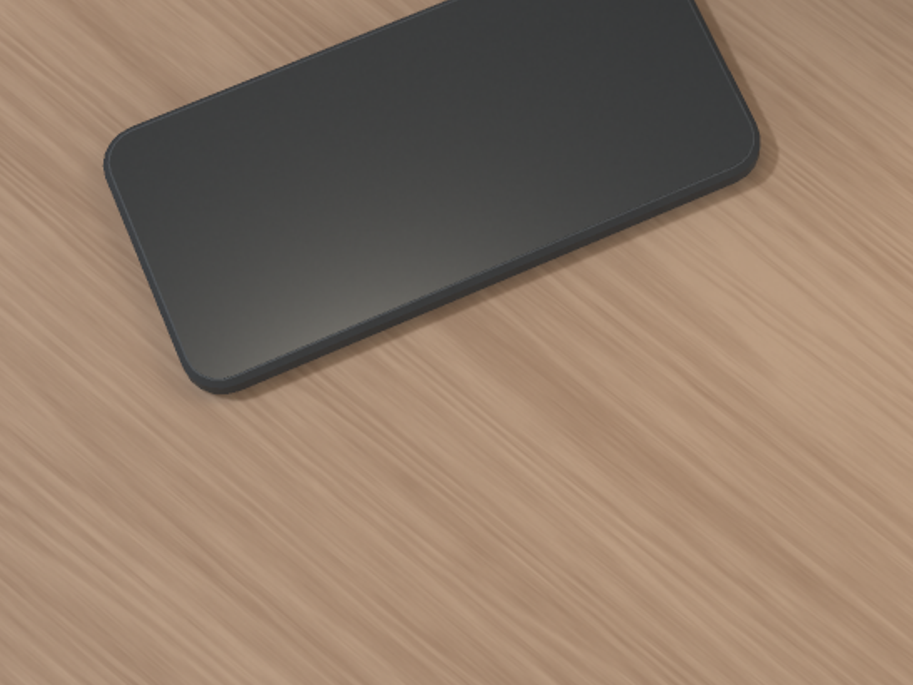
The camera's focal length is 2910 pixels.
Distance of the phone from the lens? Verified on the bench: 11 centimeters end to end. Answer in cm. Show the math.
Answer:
Physical size = 11.0 cm (from the question)
Endpoints: (146, 274), (715, 42)
Size in pixels = √((715 − 146)² + (274 − 42)²) = 614 px
Distance = focal length × physical size / size in pixels = 2910 × 11.0 / 614 = 52.1 cm
